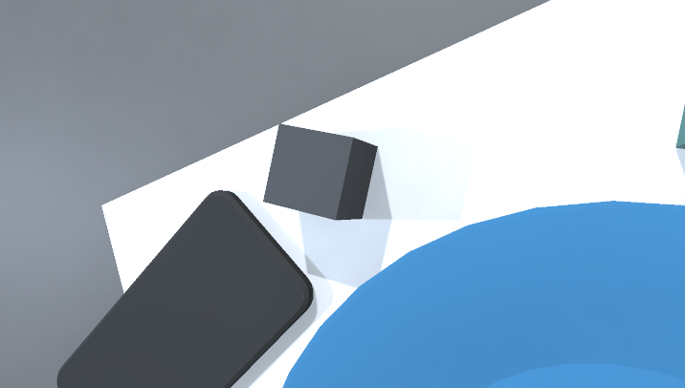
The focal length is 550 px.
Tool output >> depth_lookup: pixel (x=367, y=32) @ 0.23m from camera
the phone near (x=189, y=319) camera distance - 0.25m.
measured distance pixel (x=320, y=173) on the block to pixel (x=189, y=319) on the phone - 0.1m.
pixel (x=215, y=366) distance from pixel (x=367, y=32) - 0.16m.
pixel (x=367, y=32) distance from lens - 0.23m.
